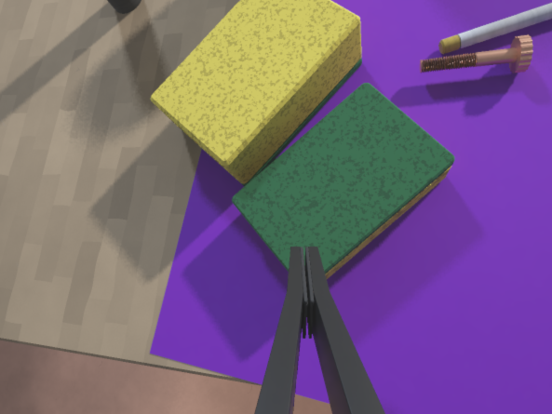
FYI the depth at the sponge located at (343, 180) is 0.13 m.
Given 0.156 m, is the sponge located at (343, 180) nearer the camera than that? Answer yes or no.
yes
